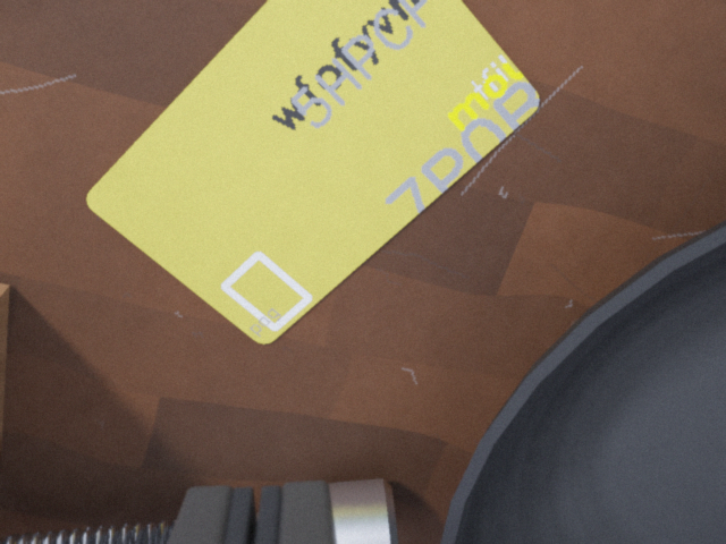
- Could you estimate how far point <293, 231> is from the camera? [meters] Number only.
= 0.161
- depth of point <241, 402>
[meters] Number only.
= 0.182
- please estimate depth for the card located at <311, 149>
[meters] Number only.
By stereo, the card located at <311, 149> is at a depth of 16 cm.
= 0.16
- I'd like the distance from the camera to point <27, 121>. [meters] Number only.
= 0.154
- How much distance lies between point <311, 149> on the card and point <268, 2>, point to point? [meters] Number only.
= 0.032
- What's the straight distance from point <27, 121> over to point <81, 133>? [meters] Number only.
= 0.011
